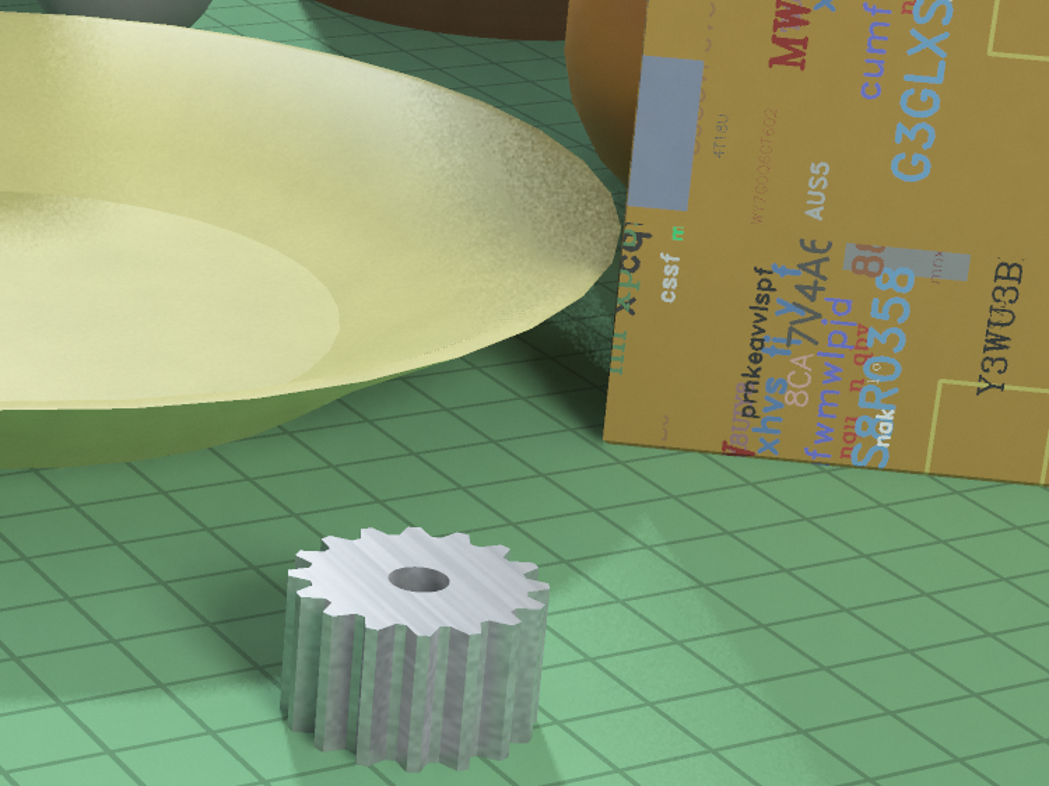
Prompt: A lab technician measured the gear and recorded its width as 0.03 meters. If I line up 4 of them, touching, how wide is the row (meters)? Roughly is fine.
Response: 0.12

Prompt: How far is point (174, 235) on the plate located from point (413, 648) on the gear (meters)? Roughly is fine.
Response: 0.18

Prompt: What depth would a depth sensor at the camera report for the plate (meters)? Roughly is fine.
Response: 0.54

